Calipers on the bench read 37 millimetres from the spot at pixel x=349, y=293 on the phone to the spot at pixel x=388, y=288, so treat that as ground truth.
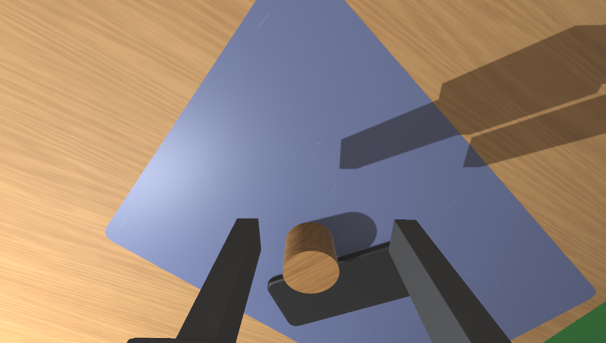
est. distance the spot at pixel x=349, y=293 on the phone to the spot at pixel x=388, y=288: 37 millimetres.
